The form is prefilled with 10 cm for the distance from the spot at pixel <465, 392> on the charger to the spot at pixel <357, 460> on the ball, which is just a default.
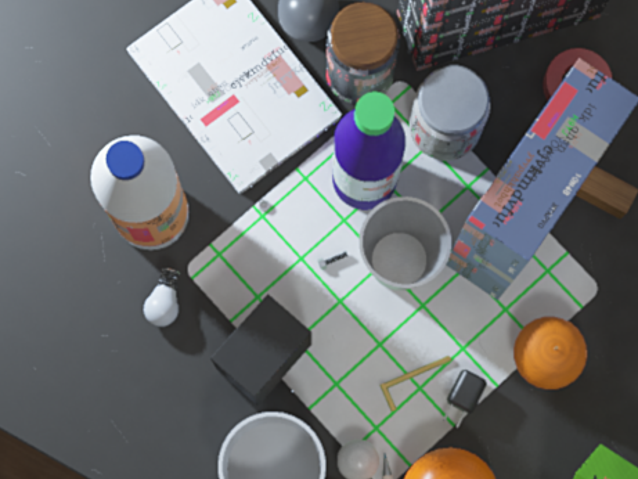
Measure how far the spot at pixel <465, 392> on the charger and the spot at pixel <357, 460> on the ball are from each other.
about 11 cm
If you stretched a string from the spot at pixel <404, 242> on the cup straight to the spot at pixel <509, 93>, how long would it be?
about 17 cm
